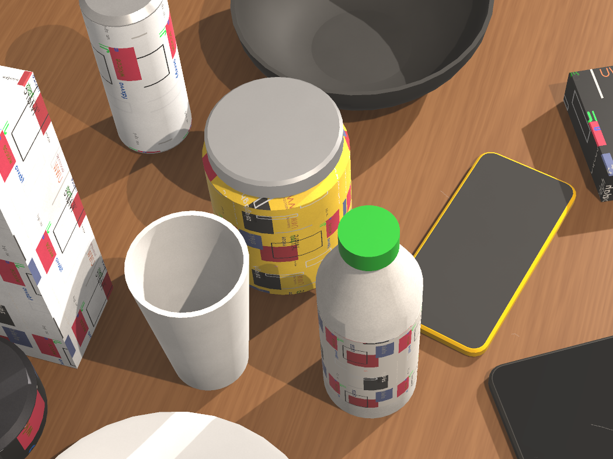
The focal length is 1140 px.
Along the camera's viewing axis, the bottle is 570 mm out.
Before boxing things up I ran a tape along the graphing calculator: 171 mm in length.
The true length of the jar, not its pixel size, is 136 mm.
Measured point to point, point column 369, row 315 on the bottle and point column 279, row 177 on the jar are 97 mm apart.
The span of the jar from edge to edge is 82 mm.
